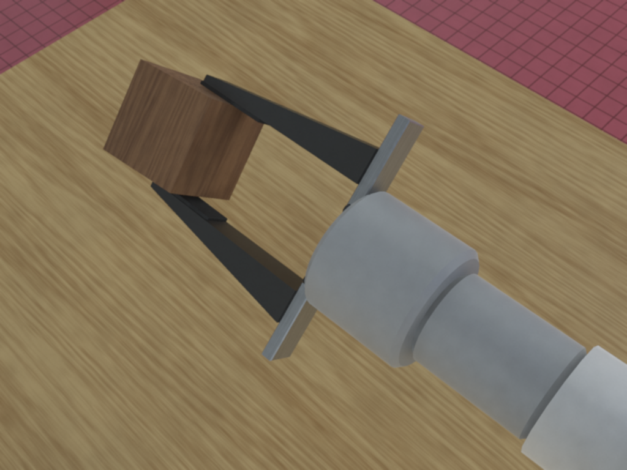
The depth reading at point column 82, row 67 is 0.559 metres.
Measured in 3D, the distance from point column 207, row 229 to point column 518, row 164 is 0.217 metres.
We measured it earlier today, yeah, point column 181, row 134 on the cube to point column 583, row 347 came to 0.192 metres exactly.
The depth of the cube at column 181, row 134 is 0.359 metres.
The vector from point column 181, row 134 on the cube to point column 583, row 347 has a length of 0.192 metres.
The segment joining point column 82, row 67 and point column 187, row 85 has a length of 0.23 metres.
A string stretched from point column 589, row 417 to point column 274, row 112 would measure 0.18 metres.
